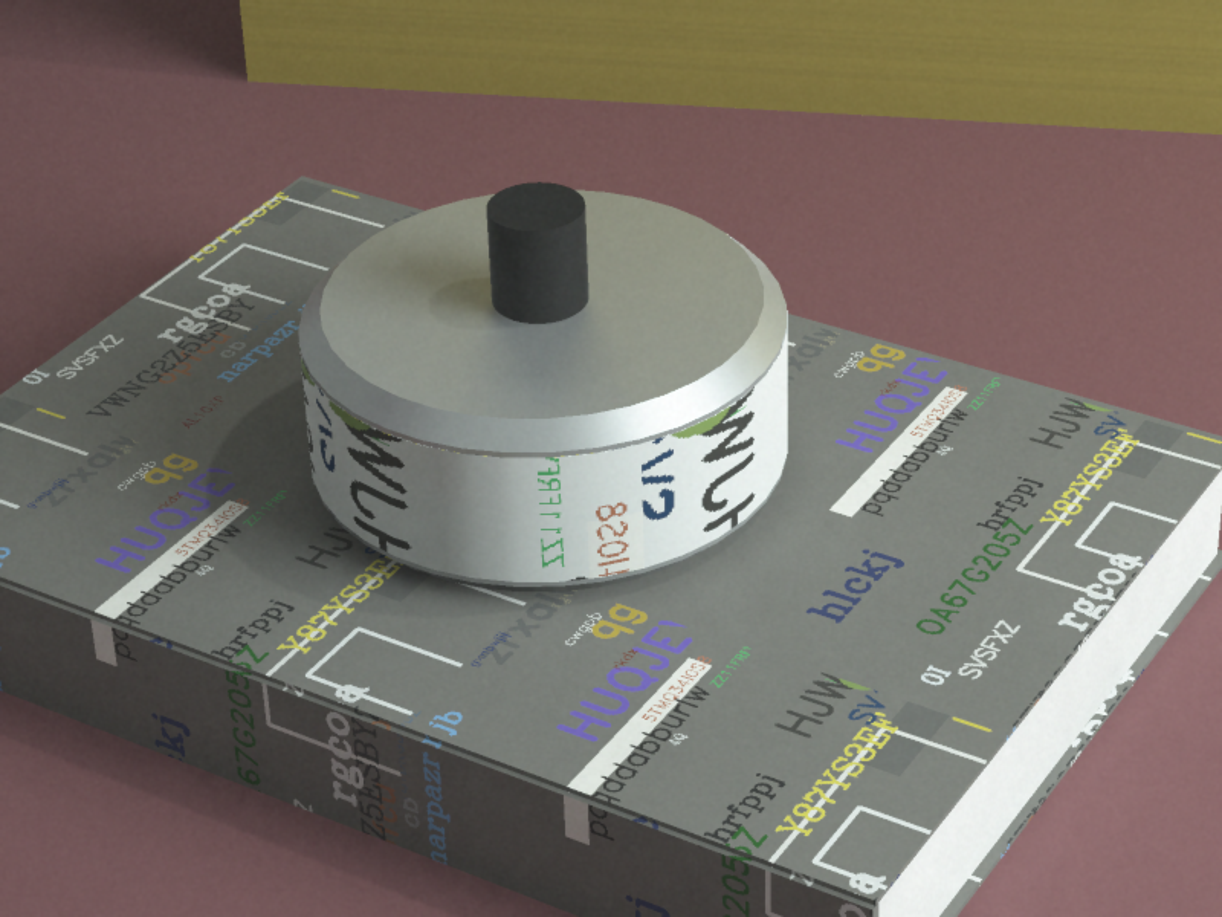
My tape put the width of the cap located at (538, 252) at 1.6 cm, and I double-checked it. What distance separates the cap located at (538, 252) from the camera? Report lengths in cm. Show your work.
Actual size ≈ 1.6 cm (as stated)
Edge pixels: (489, 255), (585, 250)
Size in the image = √((585 - 489)² + (255 - 250)²) = 96 px
Focal length ≈ 3240 px
Distance from the camera = focal length × actual size / size in the image = 3240 × 1.6 / 96 = 54.0 cm
